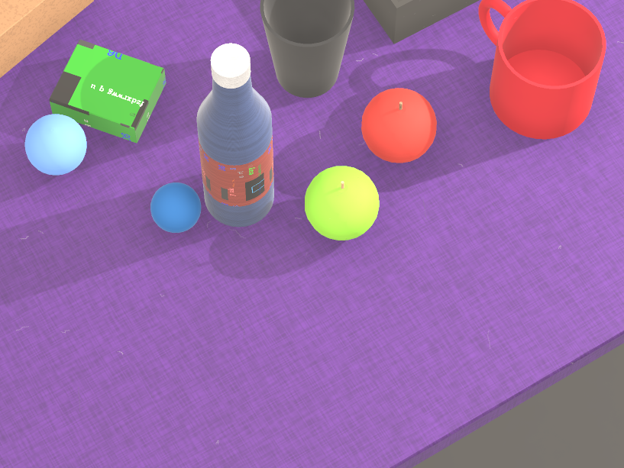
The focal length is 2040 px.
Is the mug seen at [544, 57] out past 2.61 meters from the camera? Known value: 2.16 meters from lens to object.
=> No
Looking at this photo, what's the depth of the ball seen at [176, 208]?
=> ~2.03 meters
